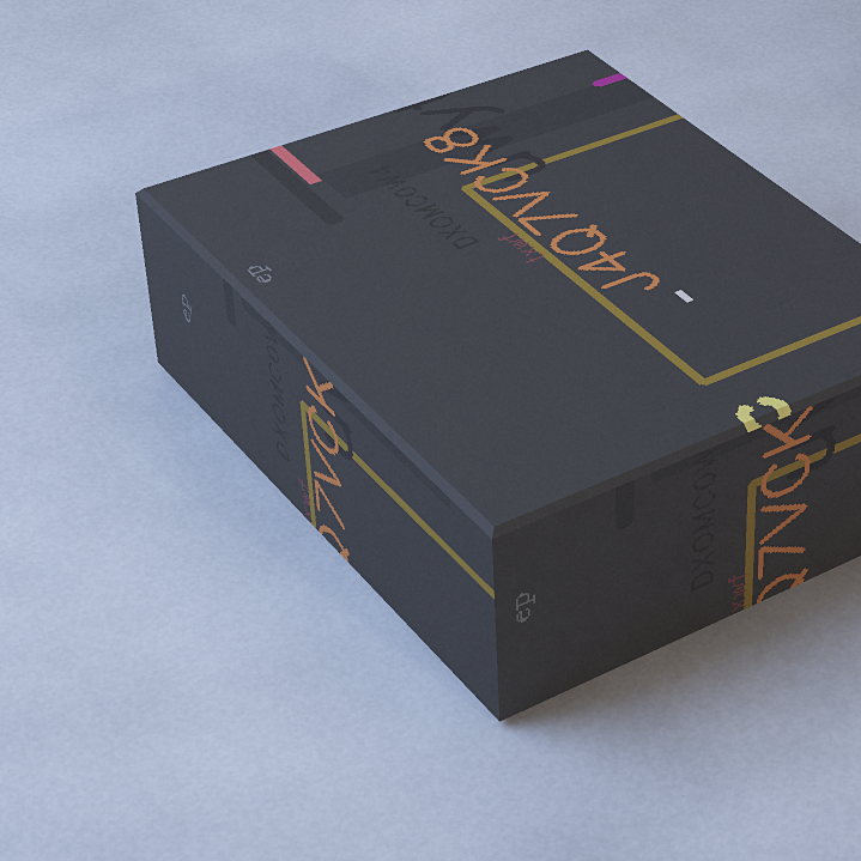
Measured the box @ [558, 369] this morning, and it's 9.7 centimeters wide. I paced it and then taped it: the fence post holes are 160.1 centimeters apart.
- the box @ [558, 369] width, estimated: 9.7 centimeters
